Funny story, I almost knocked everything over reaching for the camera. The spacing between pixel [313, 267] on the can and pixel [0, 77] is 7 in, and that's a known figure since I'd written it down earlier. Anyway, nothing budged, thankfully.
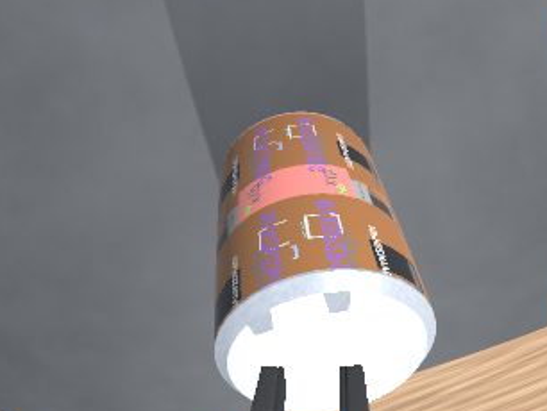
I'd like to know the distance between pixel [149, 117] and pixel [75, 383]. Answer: 9.4 in
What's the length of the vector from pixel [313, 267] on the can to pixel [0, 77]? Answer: 7 in
